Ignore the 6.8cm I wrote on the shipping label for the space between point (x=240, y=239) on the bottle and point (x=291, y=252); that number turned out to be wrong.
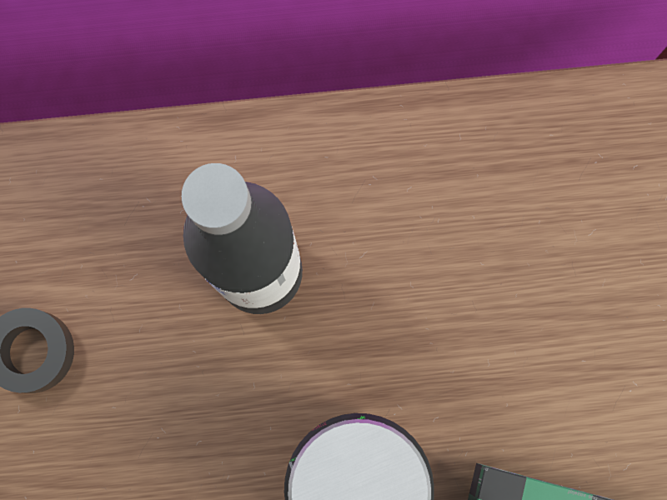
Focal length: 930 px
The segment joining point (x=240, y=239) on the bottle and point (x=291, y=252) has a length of 7.3cm.
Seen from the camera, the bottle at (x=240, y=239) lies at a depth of 46cm.
